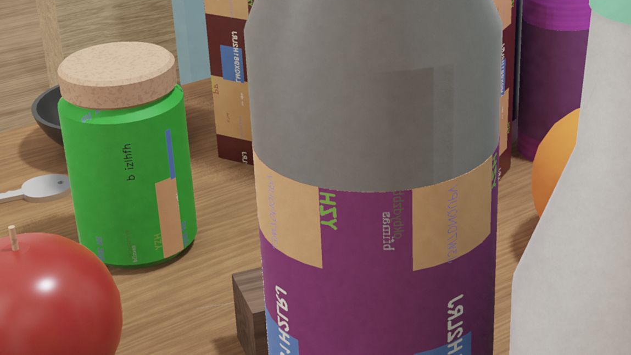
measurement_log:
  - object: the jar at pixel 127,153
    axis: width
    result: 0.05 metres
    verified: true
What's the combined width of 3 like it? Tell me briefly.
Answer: It works out to 0.15 metres.
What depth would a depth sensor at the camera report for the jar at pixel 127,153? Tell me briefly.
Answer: The depth is 0.441 metres.
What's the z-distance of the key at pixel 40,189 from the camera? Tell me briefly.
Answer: 0.53 metres.
